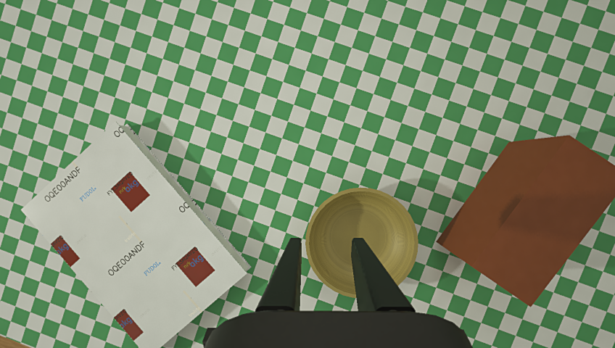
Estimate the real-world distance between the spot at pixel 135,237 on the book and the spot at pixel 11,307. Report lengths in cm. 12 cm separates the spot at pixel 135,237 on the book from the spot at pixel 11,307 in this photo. 12 cm
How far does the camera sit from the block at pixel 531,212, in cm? About 15.1 cm
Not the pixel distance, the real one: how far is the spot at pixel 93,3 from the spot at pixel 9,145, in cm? About 11.9 cm
